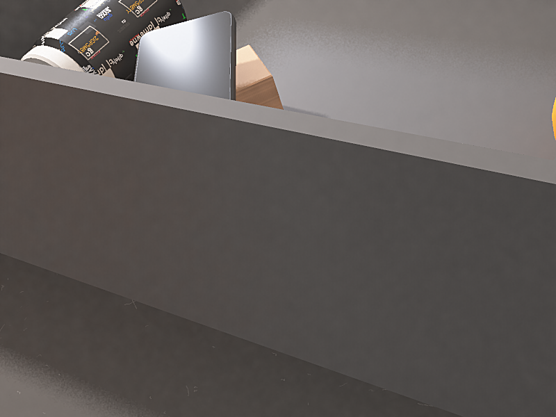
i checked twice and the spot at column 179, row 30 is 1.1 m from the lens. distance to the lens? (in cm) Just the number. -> 110
